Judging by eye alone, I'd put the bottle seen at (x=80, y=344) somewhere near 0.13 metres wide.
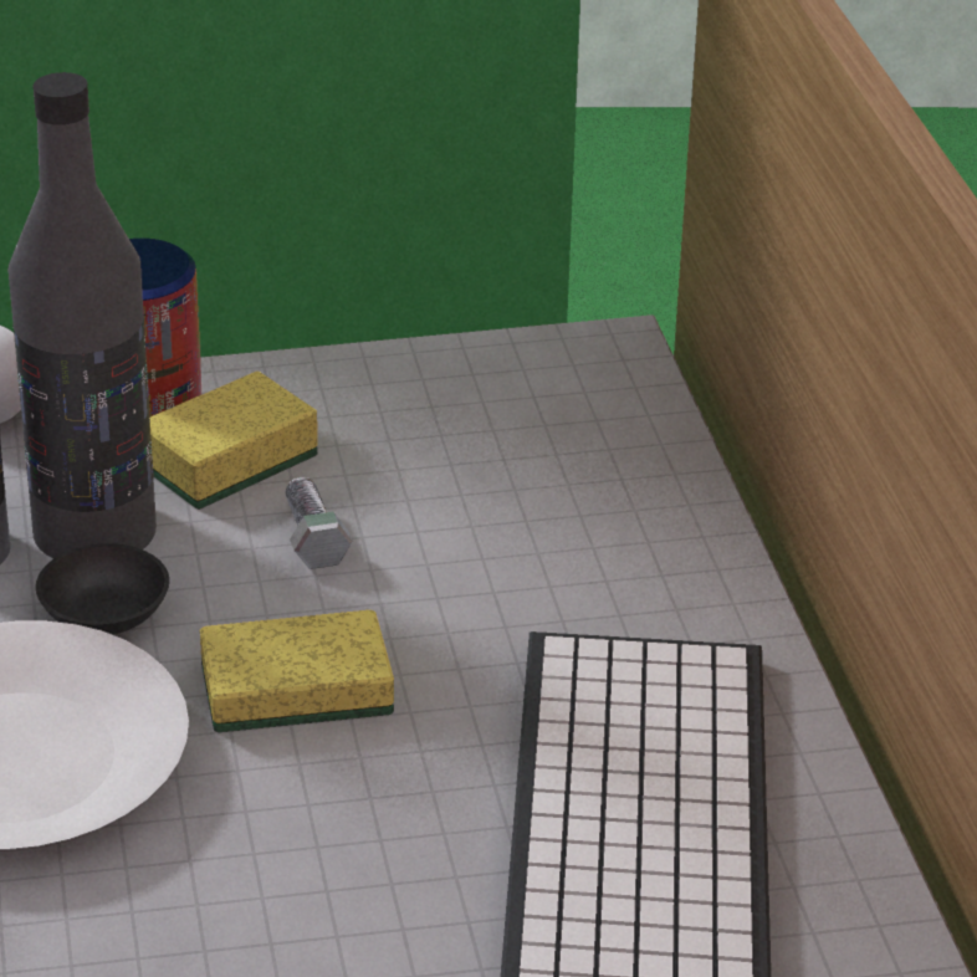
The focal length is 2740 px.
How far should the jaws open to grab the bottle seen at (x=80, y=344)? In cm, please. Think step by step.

Distance ≈ 156.7 cm
Edges: (12, 319), (142, 307)
Apparent span = √((142 − 12)² + (319 − 307)²) = 131 px
True span = distance × apparent span / focal length = 156.7 × 131 / 2740 = 7.5 cm
